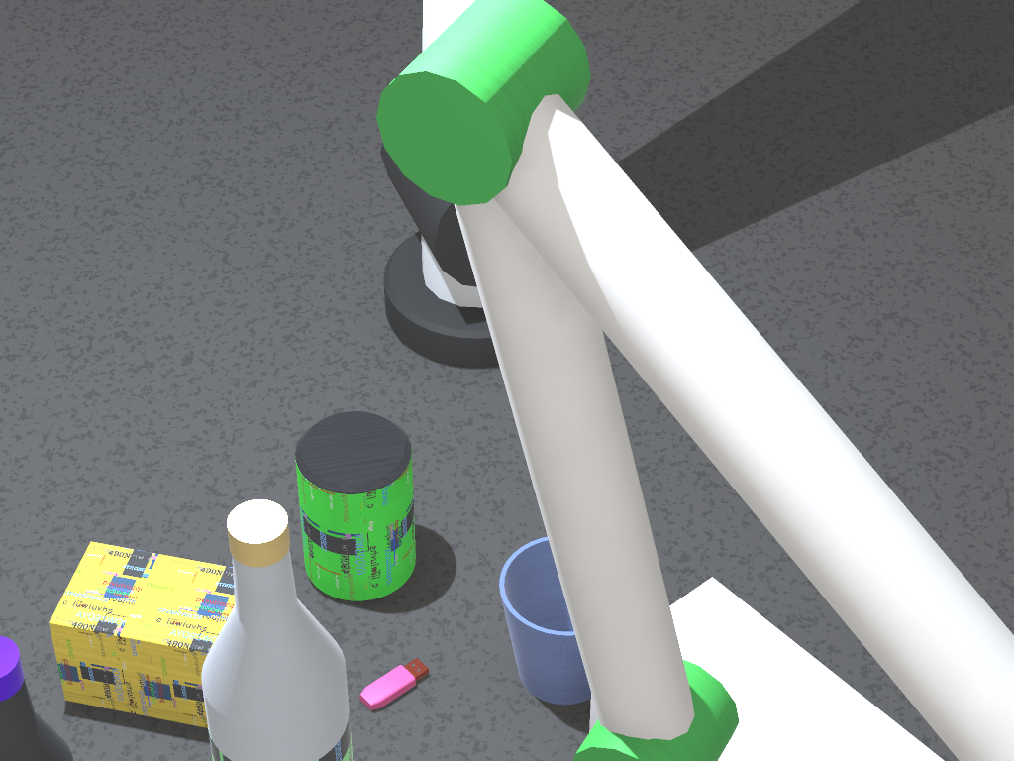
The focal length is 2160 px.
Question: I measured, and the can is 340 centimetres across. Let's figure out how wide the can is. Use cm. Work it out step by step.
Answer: 340 centimetres can't be right, so I'll go by the picture.
Distance from the camera ~ 138.1 cm
Edges: (300, 509), (413, 503)
Size in pixels = sqrt((413 - 300)**2 + (509 - 503)**2) = 113 px
Actual size = distance from the camera * size in pixels / focal length = 138.1 * 113 / 2160 = 7.2 cm
